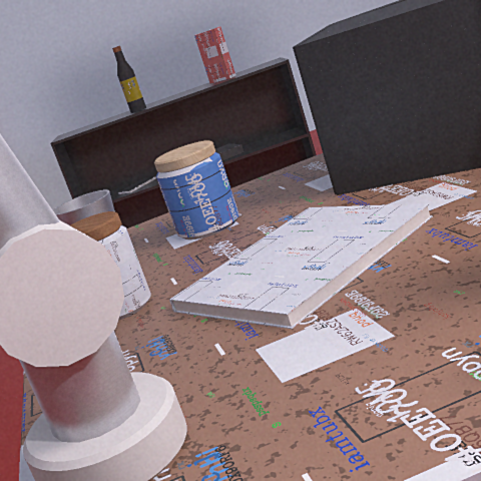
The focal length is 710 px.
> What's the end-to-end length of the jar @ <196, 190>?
The true length of the jar @ <196, 190>, not its pixel size, is 11.8 cm.
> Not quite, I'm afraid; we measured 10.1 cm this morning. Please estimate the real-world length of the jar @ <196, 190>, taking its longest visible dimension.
The overall length of the jar @ <196, 190> works out to 10.1 cm.
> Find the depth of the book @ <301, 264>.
The book @ <301, 264> sits 57.9 cm from the camera.
